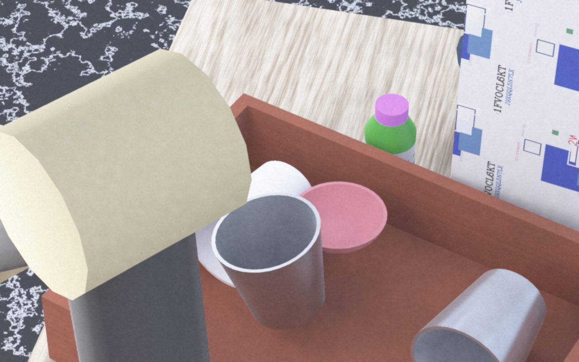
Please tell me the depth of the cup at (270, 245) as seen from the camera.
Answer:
~59.5 in
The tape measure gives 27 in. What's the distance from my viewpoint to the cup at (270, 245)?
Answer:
27 in
